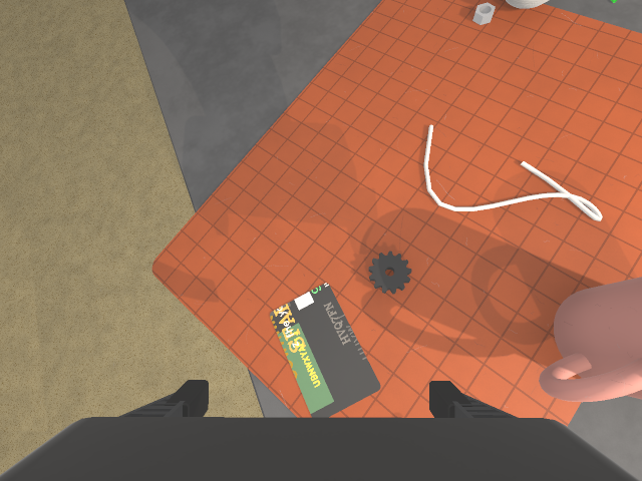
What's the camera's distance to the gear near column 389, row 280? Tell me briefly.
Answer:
Around 22.4 cm.
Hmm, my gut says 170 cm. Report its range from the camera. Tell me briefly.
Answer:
I'd say 22.4 cm.
